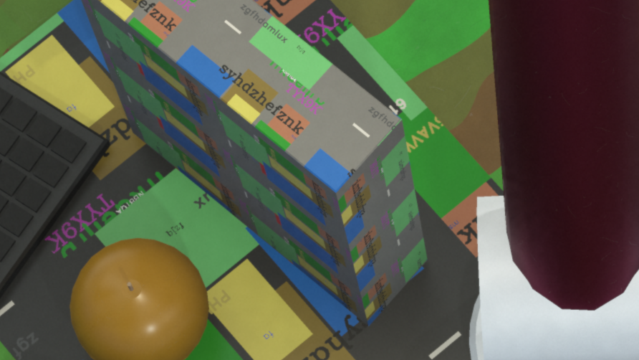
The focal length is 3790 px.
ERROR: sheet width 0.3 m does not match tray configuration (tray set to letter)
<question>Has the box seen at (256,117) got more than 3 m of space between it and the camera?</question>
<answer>nope</answer>
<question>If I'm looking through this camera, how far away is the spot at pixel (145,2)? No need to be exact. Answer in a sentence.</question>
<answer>Measured from the camera, the spot at pixel (145,2) is 2.1 m away.</answer>
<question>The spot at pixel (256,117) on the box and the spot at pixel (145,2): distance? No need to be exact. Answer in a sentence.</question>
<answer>Going straight from the spot at pixel (256,117) on the box to the spot at pixel (145,2) covers 0.1 m.</answer>
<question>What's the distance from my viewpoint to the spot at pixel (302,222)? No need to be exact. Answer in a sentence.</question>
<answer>The distance between the lens and the spot at pixel (302,222) is 2.2 m.</answer>
